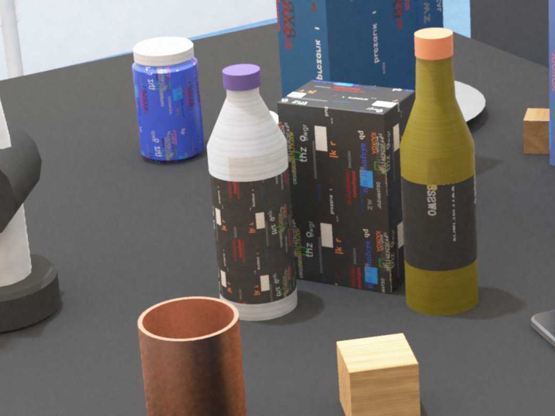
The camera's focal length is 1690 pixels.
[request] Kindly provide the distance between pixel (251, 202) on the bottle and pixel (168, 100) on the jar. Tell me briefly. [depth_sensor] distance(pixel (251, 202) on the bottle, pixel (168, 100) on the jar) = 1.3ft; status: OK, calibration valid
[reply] 1.3ft, as you mentioned.
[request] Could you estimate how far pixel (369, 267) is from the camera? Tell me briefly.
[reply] That's 4.7ft.
